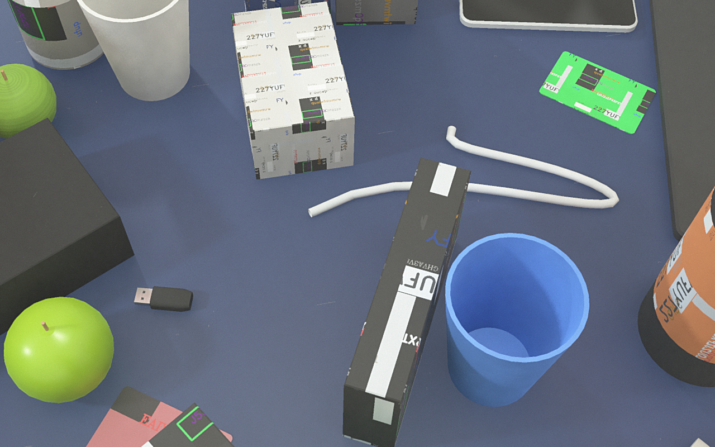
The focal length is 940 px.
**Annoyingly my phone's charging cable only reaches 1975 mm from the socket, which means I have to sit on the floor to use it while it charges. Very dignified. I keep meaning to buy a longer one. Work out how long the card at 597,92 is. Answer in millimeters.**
85 mm

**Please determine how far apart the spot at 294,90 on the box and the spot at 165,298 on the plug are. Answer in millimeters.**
182 mm

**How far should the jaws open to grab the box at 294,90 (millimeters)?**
79 mm

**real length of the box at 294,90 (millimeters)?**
133 mm

